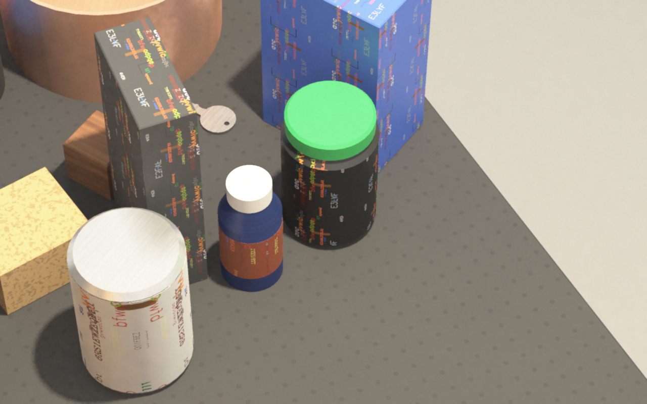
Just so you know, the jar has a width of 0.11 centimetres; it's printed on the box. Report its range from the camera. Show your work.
0.11 centimetres can't be right, so I'll go by the picture.
Actual size ≈ 6.5 cm
Edge pixels: (281, 163), (377, 163)
Size in pixels = 377 - 281 = 96 px
Focal length ≈ 1910 px
Depth = focal length · actual size / size in pixels = 1910 · 6.5 / 96 = 129.3 cm
